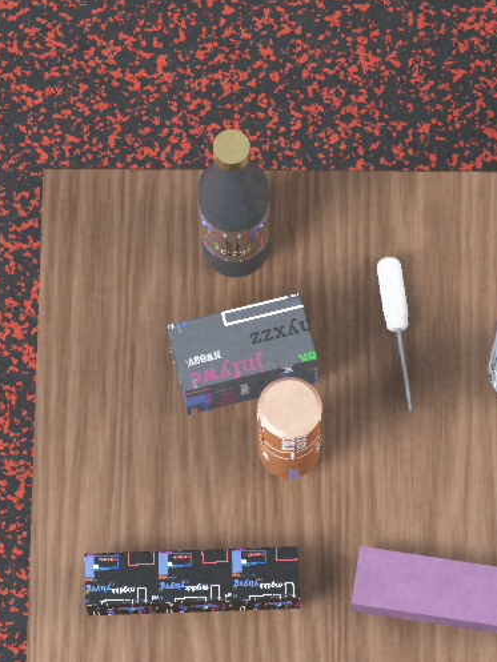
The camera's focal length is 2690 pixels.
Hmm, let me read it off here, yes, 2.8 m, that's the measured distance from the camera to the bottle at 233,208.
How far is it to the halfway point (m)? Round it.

1.4 m

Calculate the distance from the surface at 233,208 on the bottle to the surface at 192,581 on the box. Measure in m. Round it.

0.4 m

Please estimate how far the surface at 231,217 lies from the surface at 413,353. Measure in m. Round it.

0.3 m

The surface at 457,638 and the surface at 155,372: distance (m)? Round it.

0.4 m

